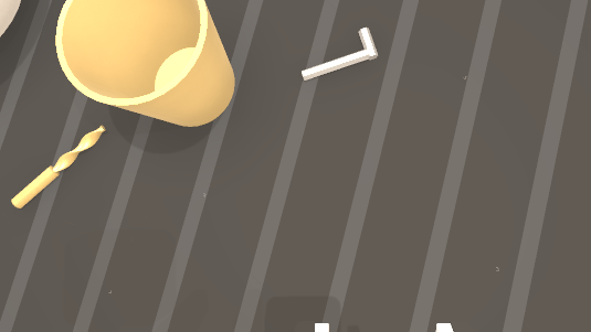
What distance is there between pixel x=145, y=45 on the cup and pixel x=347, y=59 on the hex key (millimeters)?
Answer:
Around 113 mm.
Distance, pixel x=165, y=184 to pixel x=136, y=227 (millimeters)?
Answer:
Just about 29 mm.
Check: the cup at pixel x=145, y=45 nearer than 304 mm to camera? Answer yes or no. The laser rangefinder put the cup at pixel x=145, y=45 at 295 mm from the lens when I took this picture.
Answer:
yes
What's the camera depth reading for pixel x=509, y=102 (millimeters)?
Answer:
The depth is 279 mm.
